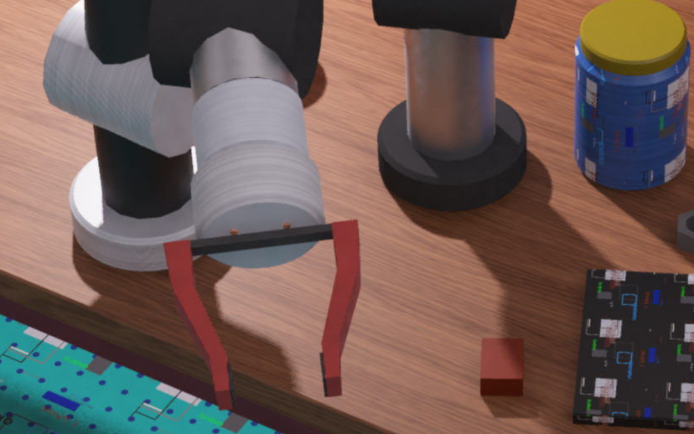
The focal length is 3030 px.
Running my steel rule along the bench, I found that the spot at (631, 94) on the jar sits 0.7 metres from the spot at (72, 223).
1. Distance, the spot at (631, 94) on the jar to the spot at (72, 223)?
It's 0.7 metres.
